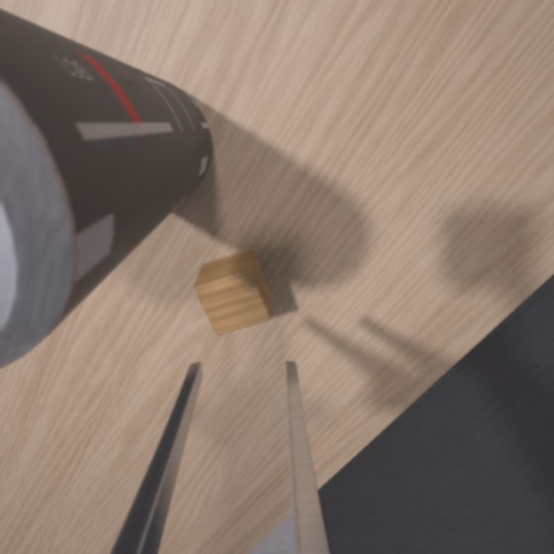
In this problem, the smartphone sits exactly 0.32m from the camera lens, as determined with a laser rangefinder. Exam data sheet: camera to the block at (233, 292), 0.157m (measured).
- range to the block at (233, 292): 0.157m
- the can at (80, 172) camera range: 0.042m
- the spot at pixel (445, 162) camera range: 0.164m
